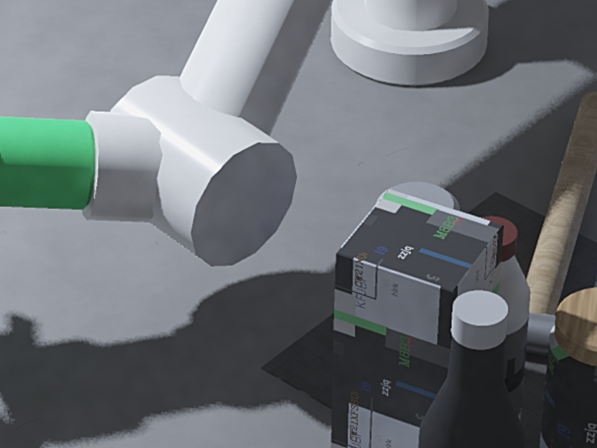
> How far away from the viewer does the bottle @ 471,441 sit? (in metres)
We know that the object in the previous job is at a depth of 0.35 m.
1.56
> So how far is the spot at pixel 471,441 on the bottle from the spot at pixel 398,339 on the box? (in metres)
0.1
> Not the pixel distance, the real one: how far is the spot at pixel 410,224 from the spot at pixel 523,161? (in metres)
0.4
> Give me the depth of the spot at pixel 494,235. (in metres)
1.63
